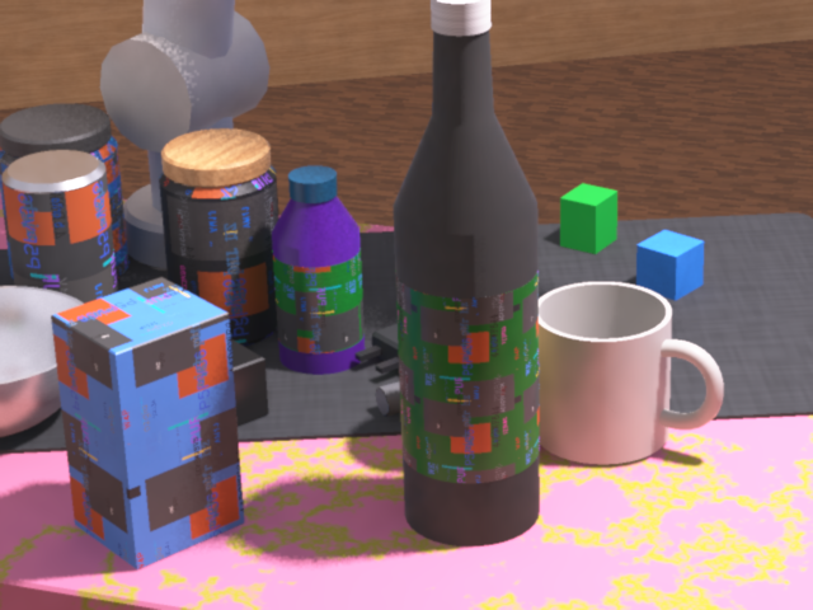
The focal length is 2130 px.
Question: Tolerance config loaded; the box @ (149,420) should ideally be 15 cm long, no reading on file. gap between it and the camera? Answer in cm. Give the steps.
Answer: Real span: about 14.8 cm
Edges: (136, 286), (167, 555)
Apparent span = sqrt((167 - 136)^2 + (555 - 286)^2) = 271 px
Distance from the camera = focal length * real span / apparent span = 2130 * 14.8 / 271 = 116.3 cm
